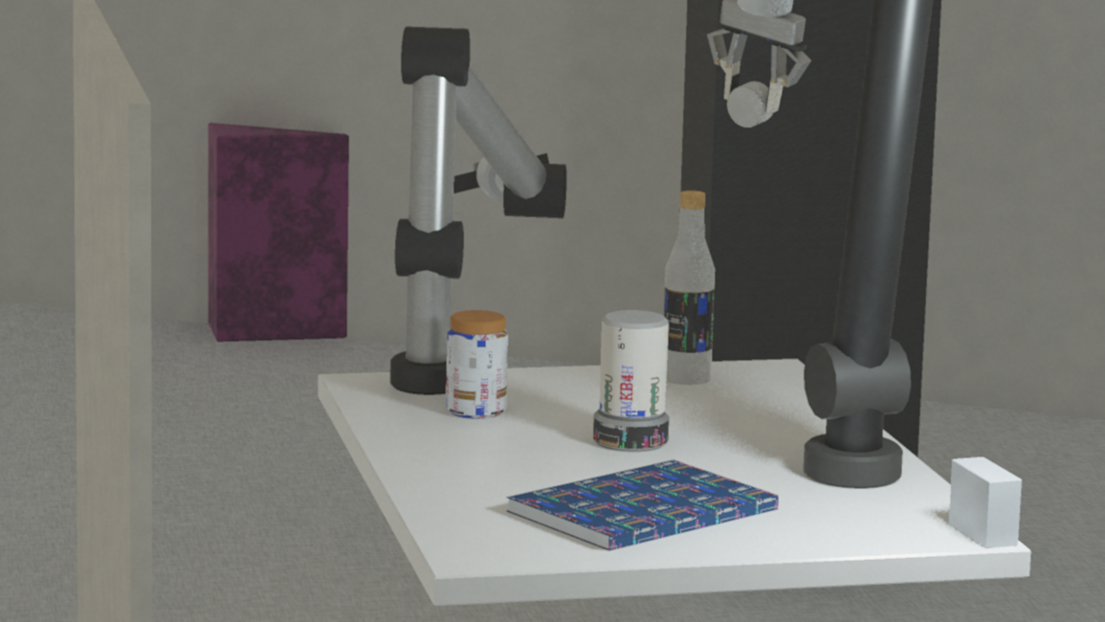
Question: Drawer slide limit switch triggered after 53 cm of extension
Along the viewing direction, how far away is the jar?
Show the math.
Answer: Physical span ≈ 12.4 cm
Opposite edges: (476, 418), (478, 310)
Span in pixels = sqrt((478 - 476)^2 + (418 - 310)^2) = 108 px
Focal length ≈ 2920 px
Depth = focal length * physical span / span in pixels = 2920 * 12.4 / 108 = 335.3 cm
